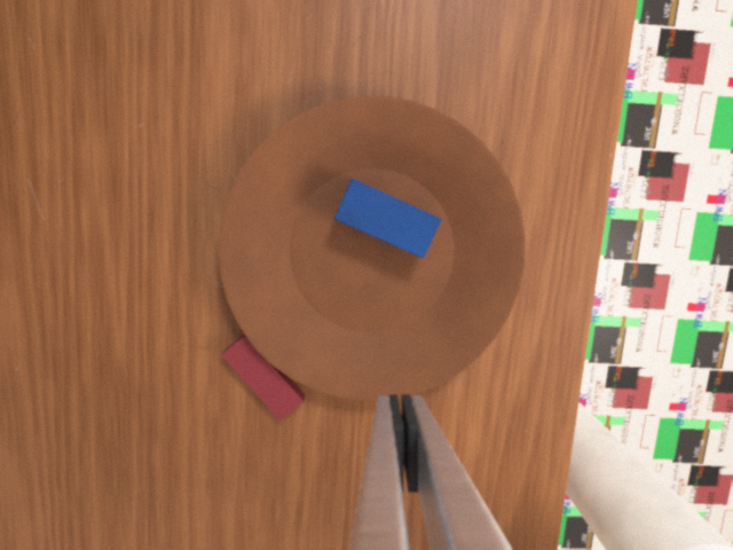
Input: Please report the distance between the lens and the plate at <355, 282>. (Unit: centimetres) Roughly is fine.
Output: 35cm.
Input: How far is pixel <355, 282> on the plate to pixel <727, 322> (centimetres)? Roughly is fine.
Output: 119cm.
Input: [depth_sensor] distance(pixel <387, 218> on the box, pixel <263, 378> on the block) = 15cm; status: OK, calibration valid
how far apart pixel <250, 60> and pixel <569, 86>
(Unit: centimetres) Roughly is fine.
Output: 22cm.
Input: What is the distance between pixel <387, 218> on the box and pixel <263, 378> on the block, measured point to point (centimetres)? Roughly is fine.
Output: 15cm.
